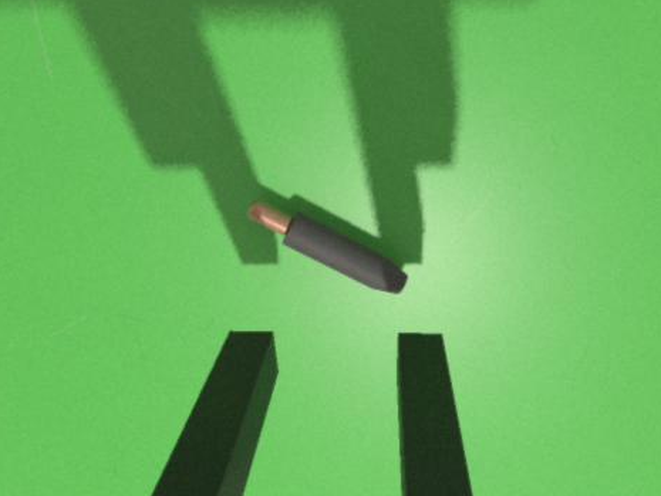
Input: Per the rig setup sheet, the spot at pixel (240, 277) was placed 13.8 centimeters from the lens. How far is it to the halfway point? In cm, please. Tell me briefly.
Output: That would be 6.9 cm.
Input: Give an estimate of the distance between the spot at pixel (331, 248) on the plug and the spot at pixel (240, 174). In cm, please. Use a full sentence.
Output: The distance from the spot at pixel (331, 248) on the plug to the spot at pixel (240, 174) is 3 cm.
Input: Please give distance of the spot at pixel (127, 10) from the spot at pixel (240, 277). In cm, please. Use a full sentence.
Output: Measured in 3D, the distance from the spot at pixel (127, 10) to the spot at pixel (240, 277) is 6.8 cm.
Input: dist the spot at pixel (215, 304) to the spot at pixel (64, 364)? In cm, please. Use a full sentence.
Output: The direct distance between the spot at pixel (215, 304) and the spot at pixel (64, 364) works out to 5.8 cm.
